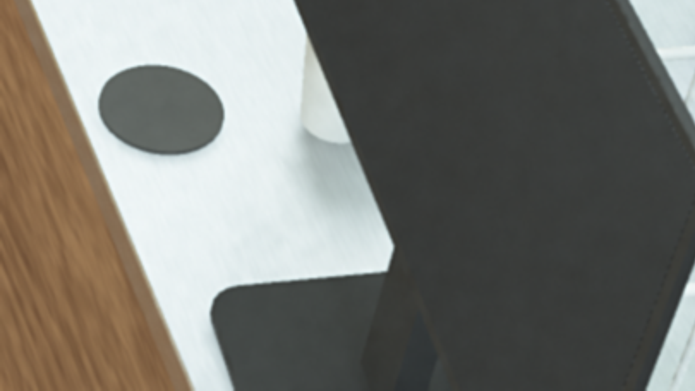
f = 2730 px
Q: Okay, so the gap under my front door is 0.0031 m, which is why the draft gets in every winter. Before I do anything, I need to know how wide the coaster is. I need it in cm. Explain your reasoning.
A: Distance from the camera ≈ 202.4 cm
Endpoints: (98, 110), (223, 110)
Span in pixels = 223 - 98 = 125 px
True span = distance from the camera * span in pixels / focal length = 202.4 * 125 / 2730 = 9.3 cm
